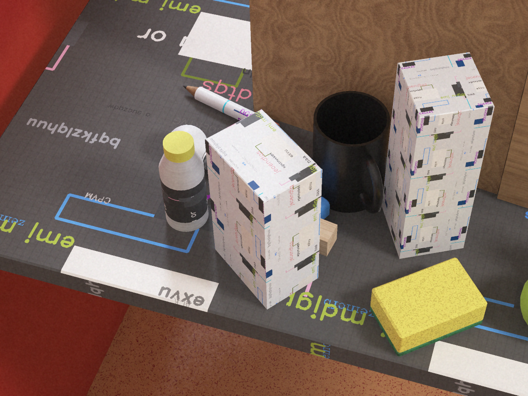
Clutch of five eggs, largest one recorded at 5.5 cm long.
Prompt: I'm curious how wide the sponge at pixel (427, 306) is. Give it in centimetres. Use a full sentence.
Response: The span of the sponge at pixel (427, 306) from edge to edge is 6.7 cm.

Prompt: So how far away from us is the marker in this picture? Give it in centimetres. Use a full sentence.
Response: The range from the camera to the marker is 116.8 cm.

